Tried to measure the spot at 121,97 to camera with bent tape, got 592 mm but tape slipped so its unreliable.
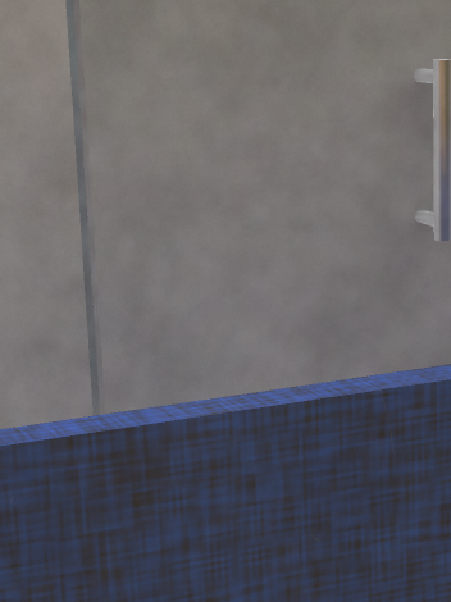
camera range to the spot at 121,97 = 883 mm
